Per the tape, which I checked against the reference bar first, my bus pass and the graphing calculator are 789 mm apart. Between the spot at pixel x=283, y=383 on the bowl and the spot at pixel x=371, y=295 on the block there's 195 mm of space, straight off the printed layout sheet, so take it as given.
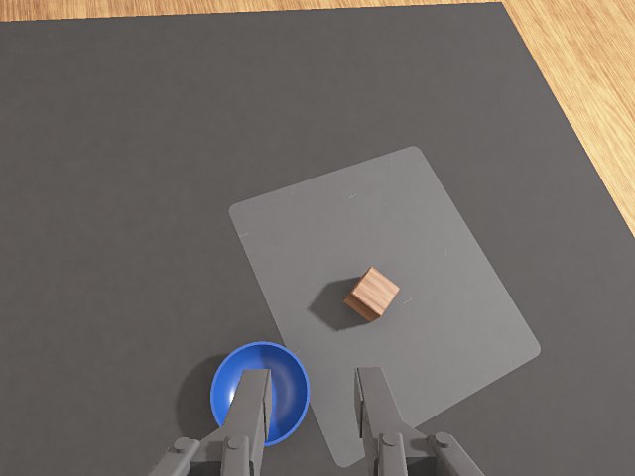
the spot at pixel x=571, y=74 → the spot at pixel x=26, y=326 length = 3082 mm
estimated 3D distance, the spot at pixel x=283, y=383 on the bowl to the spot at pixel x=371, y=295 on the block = 195 mm
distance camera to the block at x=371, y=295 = 654 mm
